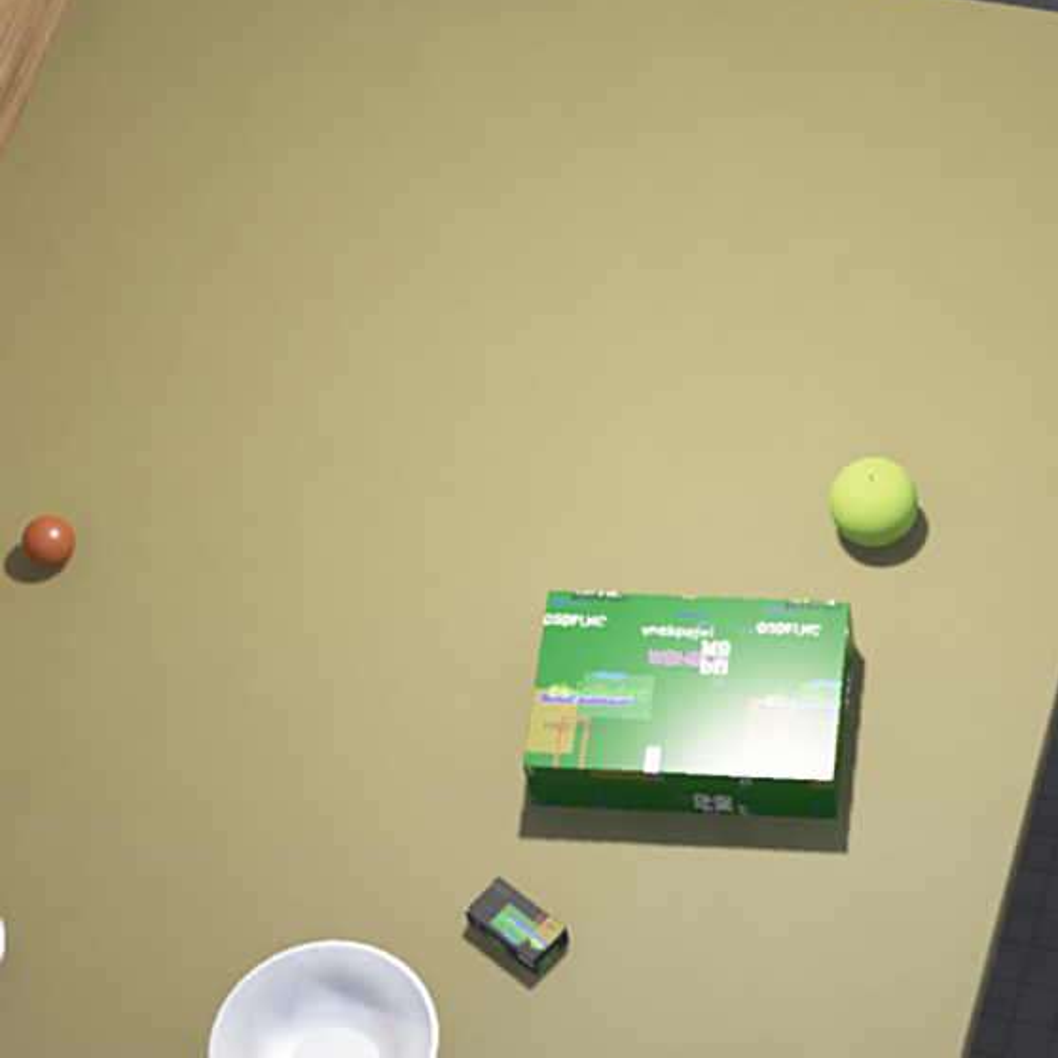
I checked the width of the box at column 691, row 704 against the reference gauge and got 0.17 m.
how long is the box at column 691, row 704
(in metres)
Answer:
0.24 m.
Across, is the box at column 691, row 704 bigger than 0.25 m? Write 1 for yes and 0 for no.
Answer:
0
